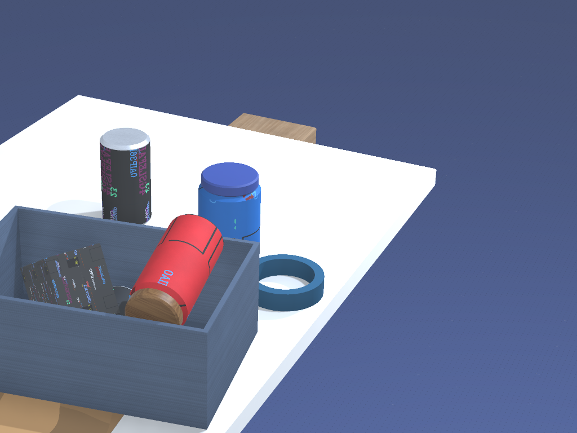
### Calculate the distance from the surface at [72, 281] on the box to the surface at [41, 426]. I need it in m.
0.16 m

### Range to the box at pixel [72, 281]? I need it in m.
1.45 m

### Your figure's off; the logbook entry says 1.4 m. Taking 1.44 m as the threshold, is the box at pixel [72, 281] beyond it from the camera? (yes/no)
no

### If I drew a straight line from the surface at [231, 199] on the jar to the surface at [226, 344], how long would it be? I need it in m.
0.26 m

